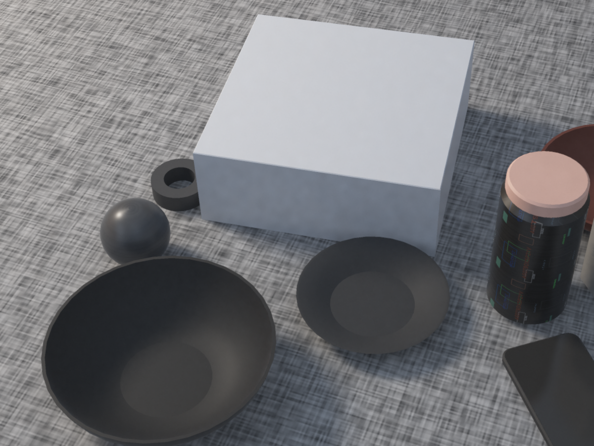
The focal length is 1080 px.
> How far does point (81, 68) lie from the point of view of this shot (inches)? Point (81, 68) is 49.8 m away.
That 49.8 m doesn't fit this picture. I'd estimate 49.8 inches.
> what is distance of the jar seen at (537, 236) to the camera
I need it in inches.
Depth: 35.1 inches.
